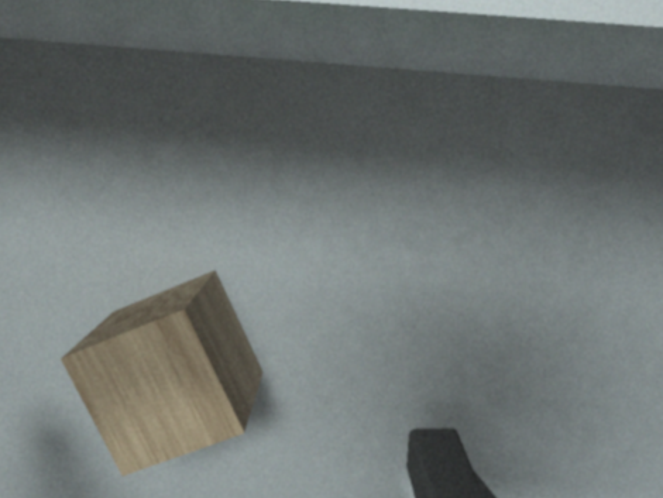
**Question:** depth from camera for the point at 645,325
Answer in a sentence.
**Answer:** Seen from the camera, the point at 645,325 lies at a depth of 149mm.

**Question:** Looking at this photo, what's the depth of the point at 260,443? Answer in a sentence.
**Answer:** In camera coordinates, the point at 260,443 has a depth of 159mm.

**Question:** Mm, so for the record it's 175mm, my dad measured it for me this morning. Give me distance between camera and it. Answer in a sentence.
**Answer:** The point at 260,443 sits 175mm from the camera.

